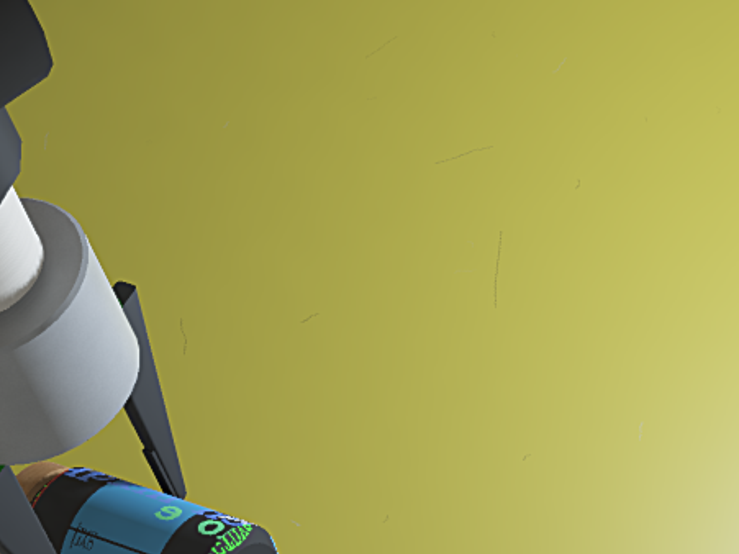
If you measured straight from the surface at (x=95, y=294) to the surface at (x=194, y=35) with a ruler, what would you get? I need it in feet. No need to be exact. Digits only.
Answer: 2
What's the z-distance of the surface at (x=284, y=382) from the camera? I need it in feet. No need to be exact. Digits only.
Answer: 7
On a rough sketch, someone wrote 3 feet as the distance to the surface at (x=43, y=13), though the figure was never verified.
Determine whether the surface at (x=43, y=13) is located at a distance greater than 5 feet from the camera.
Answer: yes
